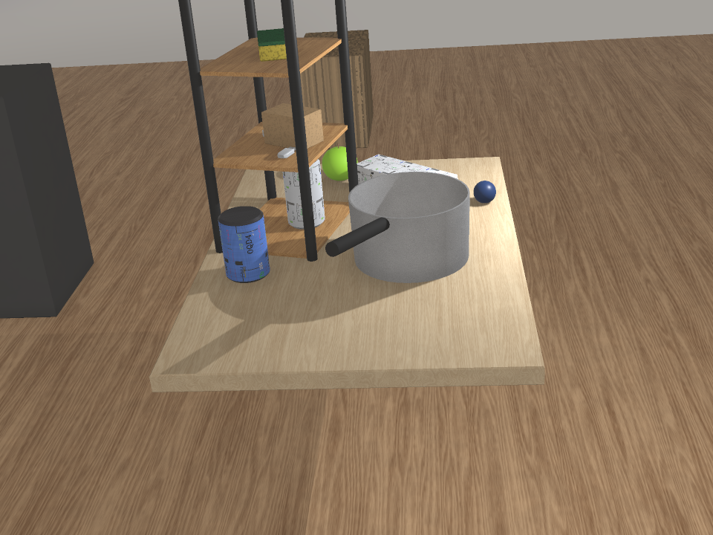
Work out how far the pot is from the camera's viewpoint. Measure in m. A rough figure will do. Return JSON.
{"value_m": 1.5}
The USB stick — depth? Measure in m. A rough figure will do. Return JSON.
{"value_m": 1.6}
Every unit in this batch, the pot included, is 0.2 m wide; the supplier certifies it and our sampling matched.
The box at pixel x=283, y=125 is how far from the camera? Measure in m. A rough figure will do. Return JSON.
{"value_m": 1.7}
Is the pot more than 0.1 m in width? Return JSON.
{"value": true}
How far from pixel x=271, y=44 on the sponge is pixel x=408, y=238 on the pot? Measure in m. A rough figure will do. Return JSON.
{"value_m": 0.4}
